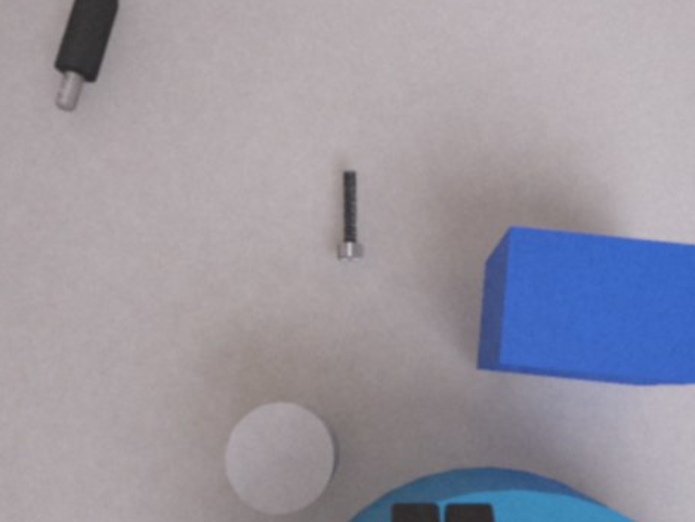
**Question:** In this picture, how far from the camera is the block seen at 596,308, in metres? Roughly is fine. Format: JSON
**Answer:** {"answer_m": 0.16}

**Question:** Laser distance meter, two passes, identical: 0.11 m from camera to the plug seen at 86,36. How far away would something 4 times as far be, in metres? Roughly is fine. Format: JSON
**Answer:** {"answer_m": 0.44}

